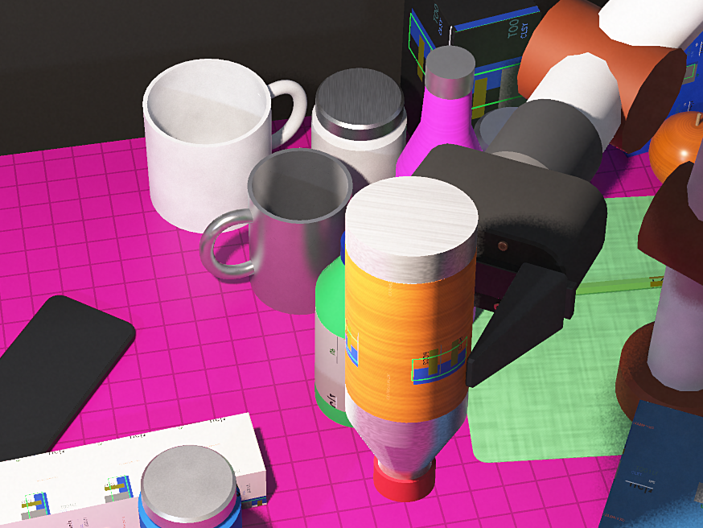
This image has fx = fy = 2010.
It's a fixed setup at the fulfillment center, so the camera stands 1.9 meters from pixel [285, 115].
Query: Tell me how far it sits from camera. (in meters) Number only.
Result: 1.9
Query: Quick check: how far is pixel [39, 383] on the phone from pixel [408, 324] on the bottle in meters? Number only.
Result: 0.51
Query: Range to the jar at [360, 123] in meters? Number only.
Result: 1.357
